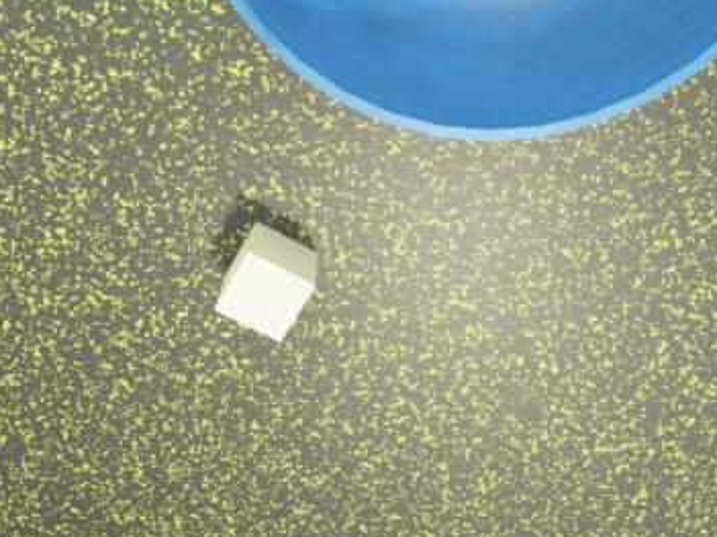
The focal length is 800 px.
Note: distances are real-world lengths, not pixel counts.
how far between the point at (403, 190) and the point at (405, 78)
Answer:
approximately 63 millimeters
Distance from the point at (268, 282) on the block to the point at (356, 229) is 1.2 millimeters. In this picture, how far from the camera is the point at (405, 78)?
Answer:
approximately 219 millimeters
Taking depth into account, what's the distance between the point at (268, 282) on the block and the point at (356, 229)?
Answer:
About 39 millimeters, going by the photo. Is 1.2 millimeters a typo?
